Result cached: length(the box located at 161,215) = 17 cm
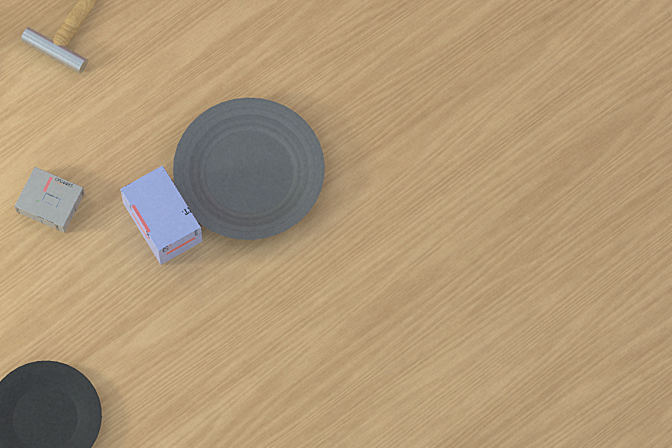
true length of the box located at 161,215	17 cm
